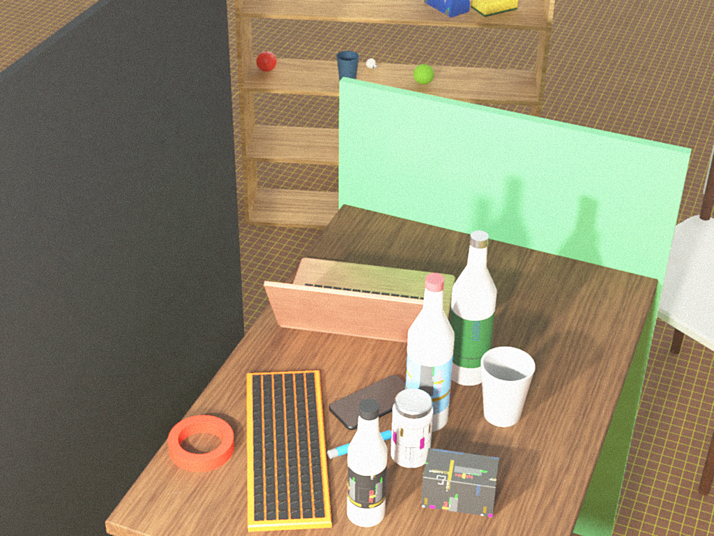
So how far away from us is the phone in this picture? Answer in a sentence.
In camera coordinates, the phone has a depth of 7.1 feet.
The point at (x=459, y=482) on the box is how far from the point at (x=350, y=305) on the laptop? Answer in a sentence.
The 3D distance between the point at (x=350, y=305) on the laptop and the point at (x=459, y=482) on the box comes to 1.3 feet.
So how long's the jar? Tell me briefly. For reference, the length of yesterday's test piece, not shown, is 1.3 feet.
Along its longest axis, the jar measures 0.4 feet.
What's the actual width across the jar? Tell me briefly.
The jar has a width of 0.2 feet.
